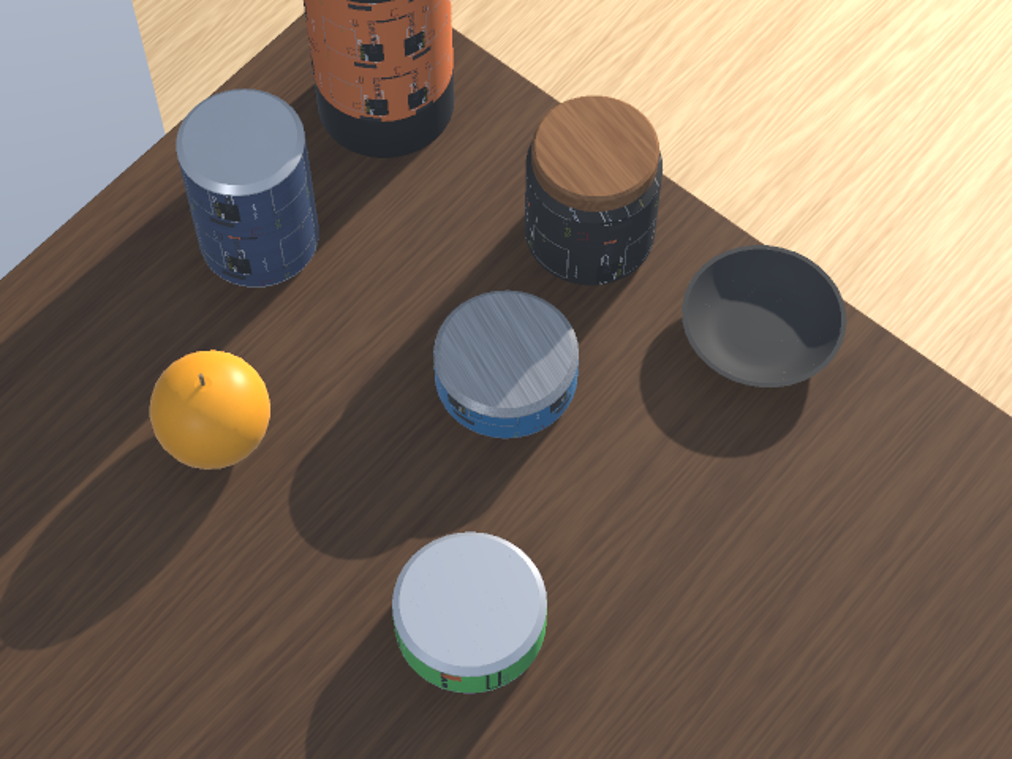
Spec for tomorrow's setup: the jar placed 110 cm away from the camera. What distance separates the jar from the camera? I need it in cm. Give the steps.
True span ≈ 7.9 cm
Edge pixels: (525, 189), (660, 189)
Apparent span = 660 - 525 = 135 px
Focal length ≈ 2060 px
Distance = focal length * true span / apparent span = 2060 * 7.9 / 135 = 120.5 cm
